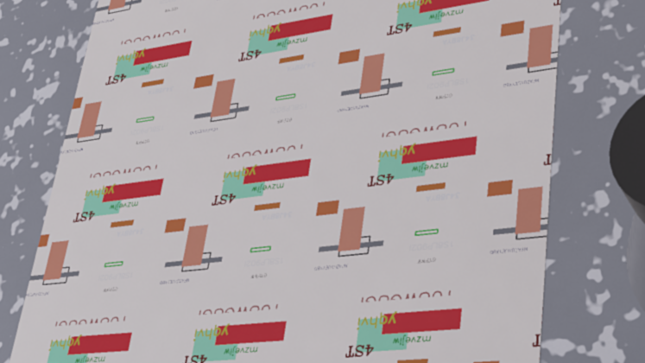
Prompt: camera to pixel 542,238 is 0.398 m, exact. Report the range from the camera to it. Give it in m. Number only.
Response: 0.398

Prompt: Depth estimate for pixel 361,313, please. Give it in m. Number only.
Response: 0.413

